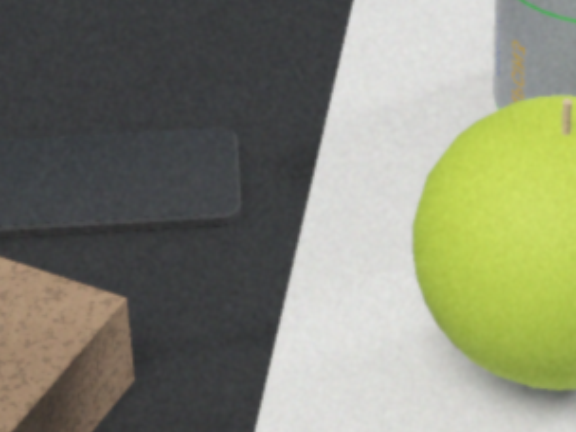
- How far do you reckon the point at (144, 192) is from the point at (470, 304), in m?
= 0.684
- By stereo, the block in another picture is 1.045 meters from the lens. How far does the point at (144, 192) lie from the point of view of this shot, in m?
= 1.349
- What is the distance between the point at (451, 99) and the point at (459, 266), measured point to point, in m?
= 0.152
